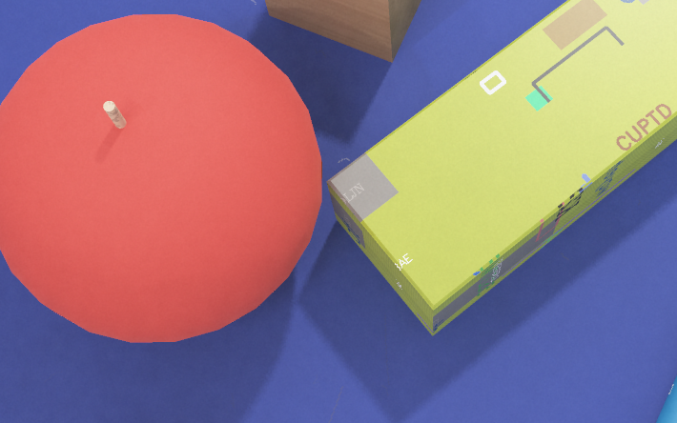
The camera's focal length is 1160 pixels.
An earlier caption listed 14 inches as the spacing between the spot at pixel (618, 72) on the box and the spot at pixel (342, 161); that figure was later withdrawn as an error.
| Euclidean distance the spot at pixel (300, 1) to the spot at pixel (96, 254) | 4 inches |
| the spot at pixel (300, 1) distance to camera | 13 inches |
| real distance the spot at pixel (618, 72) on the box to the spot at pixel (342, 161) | 3 inches |
